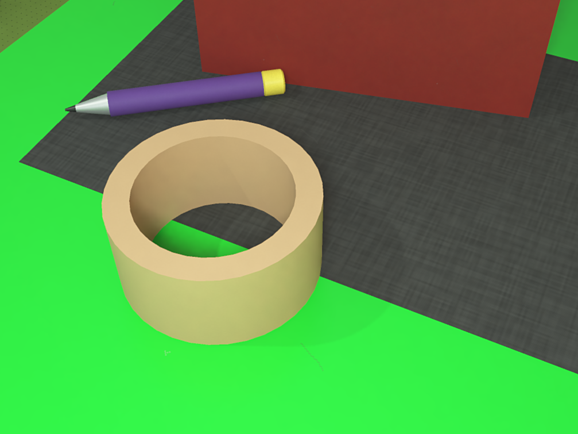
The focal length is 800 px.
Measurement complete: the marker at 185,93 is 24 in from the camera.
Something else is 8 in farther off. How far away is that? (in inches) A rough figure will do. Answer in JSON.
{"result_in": 32}
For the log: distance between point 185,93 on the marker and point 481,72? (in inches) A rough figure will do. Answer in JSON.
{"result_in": 9}
